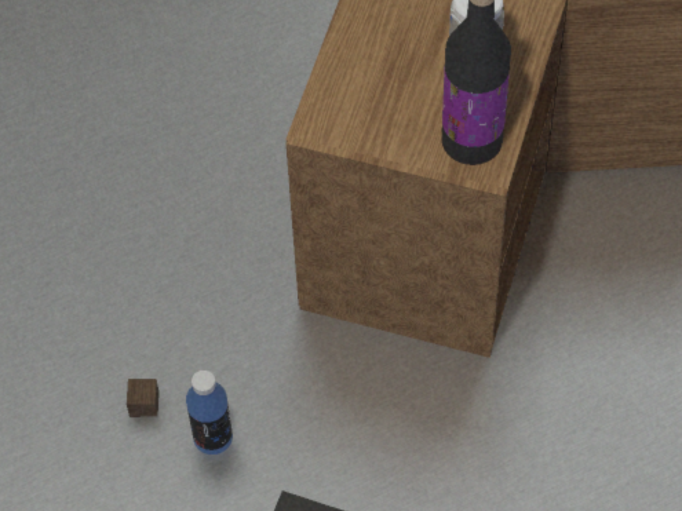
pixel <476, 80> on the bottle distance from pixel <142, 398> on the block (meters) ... 0.72
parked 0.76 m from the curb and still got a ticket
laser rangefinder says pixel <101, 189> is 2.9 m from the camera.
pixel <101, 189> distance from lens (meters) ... 2.9
